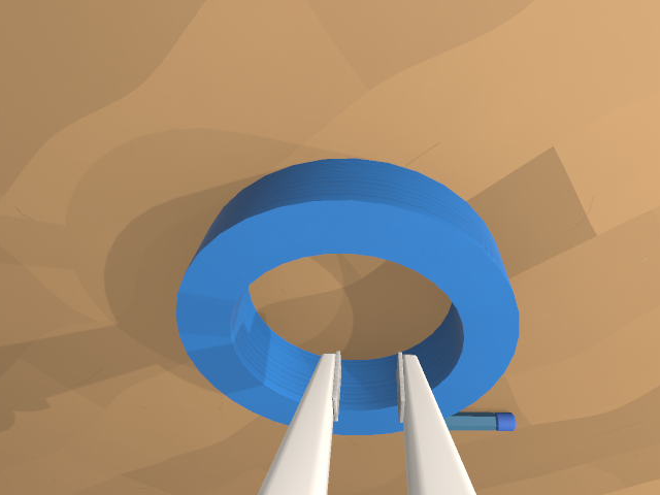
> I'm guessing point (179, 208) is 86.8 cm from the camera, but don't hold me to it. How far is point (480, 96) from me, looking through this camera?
The depth is 11.6 cm.
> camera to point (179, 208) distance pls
I'd say 14.7 cm.
